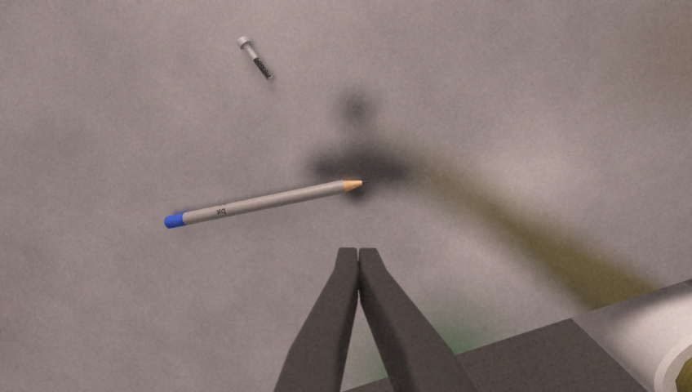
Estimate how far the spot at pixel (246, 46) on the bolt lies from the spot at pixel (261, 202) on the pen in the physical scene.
9.6 centimetres.
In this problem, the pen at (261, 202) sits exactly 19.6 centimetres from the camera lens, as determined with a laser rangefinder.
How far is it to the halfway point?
9.8 centimetres.
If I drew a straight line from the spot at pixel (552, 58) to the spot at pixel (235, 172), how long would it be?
21.2 centimetres.
